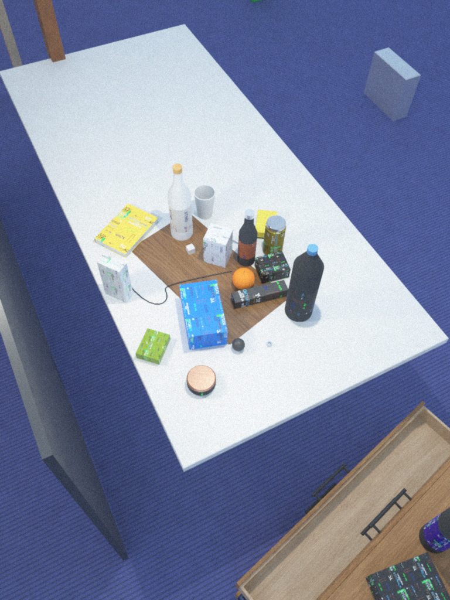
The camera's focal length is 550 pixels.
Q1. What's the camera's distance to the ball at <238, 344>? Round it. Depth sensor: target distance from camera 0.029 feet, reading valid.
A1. About 5 feet, going by the photo. Is 0.029 feet a typo?

